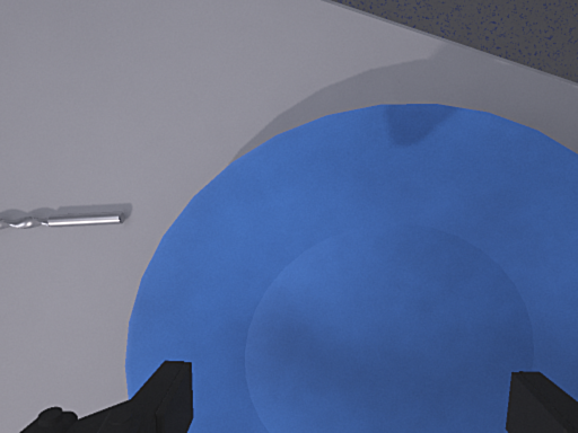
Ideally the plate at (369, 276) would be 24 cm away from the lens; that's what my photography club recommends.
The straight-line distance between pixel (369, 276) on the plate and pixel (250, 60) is 12.2 cm.
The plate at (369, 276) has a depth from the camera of 20.4 cm.
